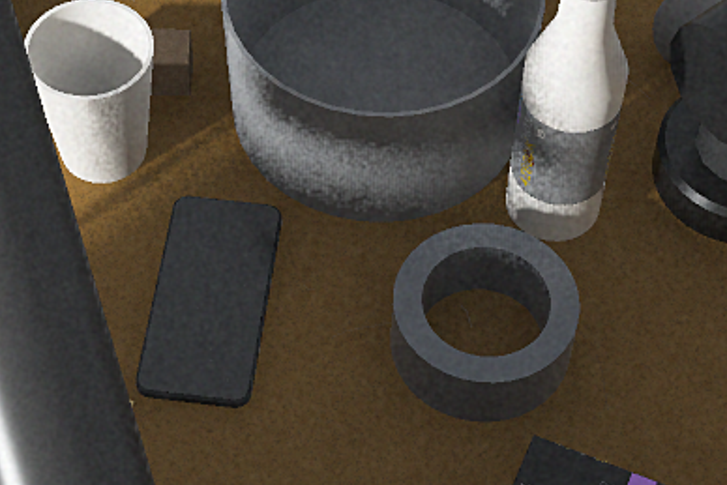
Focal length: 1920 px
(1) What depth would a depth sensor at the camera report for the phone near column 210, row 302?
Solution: 1178 mm
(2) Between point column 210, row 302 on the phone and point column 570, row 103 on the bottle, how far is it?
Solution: 254 mm
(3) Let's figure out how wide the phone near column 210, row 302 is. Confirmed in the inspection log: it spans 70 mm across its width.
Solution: 70 mm
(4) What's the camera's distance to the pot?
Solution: 1310 mm
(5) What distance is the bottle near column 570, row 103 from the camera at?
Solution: 1102 mm
